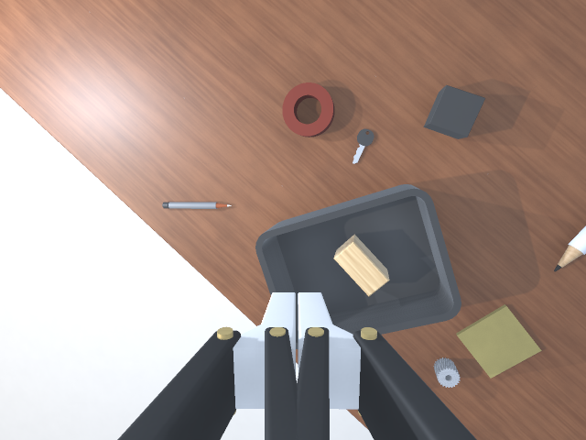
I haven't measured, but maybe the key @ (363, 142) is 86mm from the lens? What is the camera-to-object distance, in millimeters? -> 418
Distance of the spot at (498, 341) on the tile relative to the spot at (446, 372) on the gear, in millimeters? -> 71
